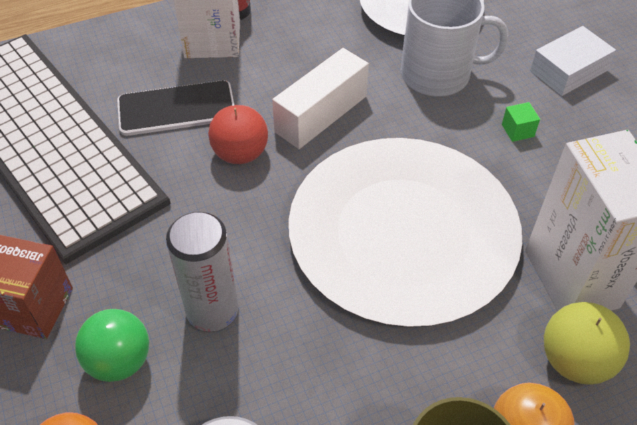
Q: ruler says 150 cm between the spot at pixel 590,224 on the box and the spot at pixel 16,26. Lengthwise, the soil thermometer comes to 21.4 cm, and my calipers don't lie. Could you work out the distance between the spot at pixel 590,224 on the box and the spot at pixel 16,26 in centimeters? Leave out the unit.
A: 150
